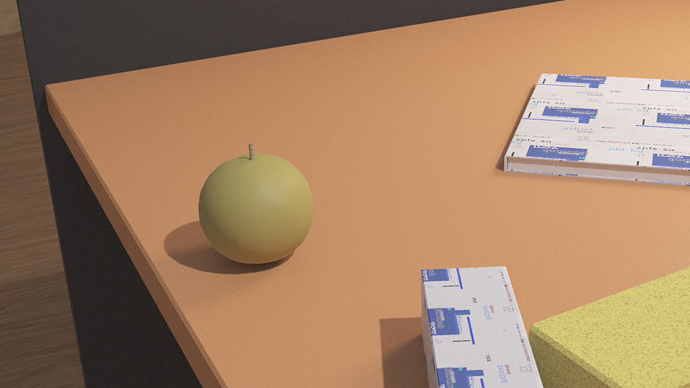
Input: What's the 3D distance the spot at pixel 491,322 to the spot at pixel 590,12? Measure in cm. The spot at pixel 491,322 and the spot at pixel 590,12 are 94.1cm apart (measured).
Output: 94.1
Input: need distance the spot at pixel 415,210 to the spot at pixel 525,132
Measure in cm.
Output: 17.9
